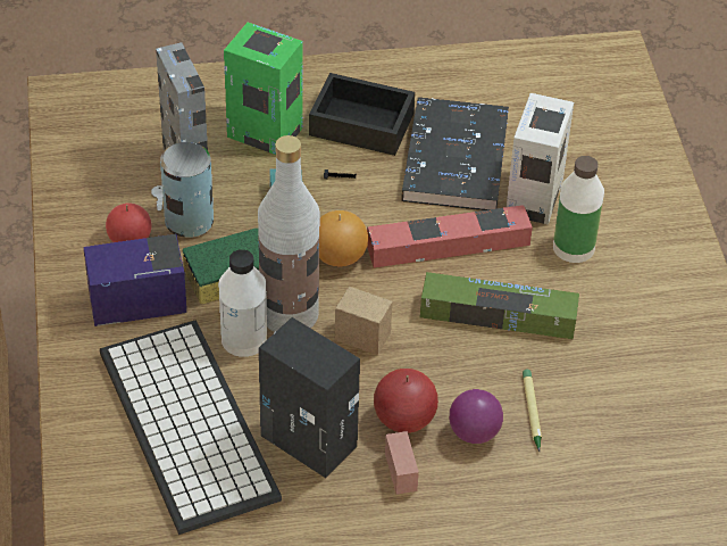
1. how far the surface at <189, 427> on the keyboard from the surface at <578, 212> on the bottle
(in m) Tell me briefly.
Just about 0.58 meters.
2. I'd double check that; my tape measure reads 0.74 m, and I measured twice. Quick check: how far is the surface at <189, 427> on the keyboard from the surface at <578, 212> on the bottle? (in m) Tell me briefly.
It comes to 0.74 meters.
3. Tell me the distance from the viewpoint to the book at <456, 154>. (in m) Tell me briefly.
That's 3.38 meters.
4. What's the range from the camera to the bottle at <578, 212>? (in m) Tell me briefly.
3.16 meters from the camera.
